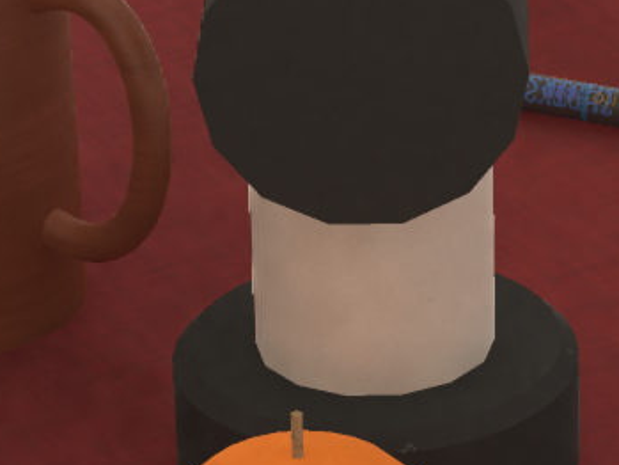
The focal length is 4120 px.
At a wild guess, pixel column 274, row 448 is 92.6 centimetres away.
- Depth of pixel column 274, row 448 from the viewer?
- 87.2 centimetres.
